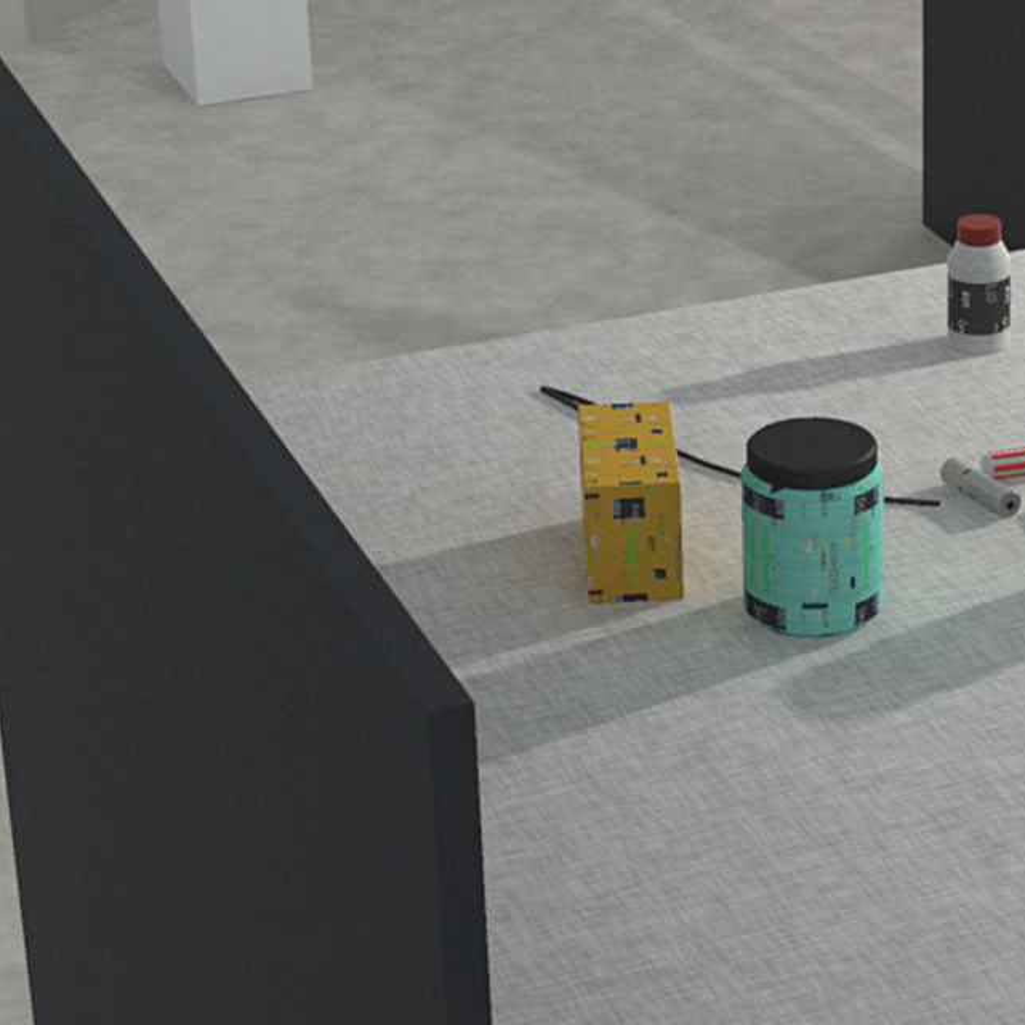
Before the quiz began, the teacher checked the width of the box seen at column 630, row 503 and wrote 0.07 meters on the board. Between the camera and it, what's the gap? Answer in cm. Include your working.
Actual size ≈ 7.0 cm (as stated)
Endpoints: (581, 504), (679, 500)
Apparent size = √((679 - 581)² + (504 - 500)²) = 98 px
Focal length ≈ 3790 px
Depth = focal length · actual size / apparent size = 3790 · 7.0 / 98 = 270.7 cm
